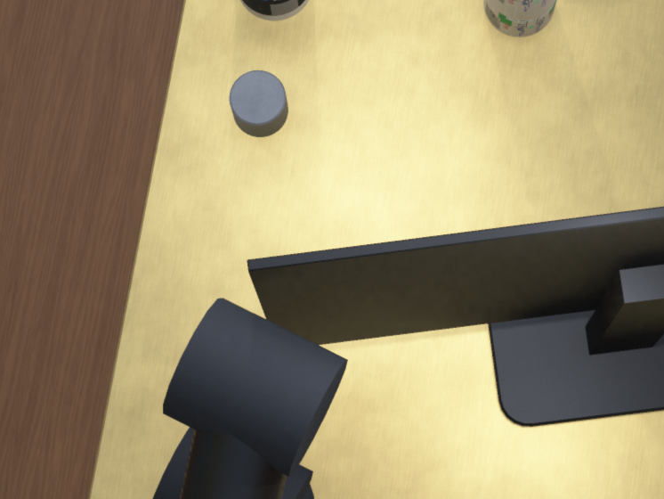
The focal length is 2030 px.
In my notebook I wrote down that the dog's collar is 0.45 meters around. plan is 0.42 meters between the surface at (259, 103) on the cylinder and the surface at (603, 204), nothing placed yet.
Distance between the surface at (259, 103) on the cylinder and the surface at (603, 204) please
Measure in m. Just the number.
0.32
